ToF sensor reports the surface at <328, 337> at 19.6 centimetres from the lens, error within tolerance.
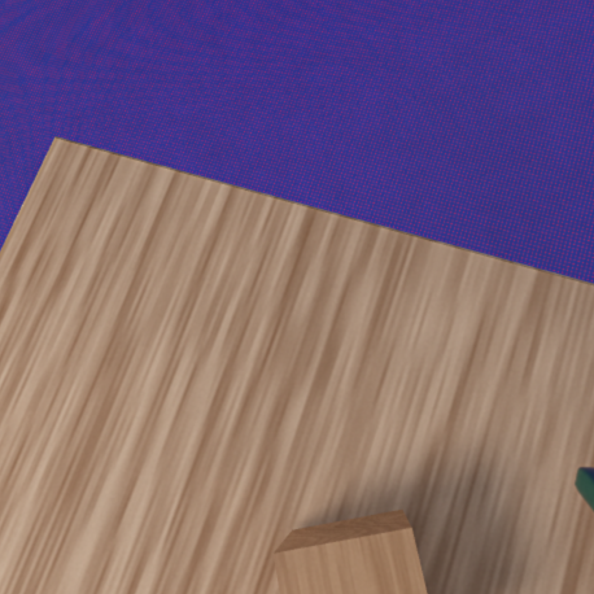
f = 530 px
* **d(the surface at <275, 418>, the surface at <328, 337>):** 3.5 centimetres.
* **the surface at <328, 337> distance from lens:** 19.6 centimetres.
